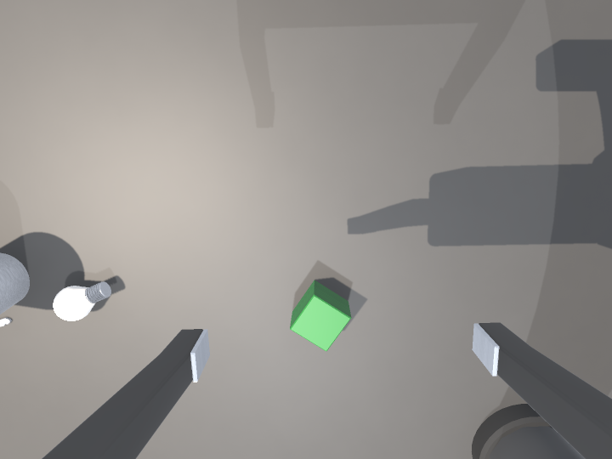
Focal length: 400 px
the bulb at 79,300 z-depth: 32 centimeters.
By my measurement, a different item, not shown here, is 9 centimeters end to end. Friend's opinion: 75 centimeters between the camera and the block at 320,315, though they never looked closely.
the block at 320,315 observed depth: 31 centimeters.
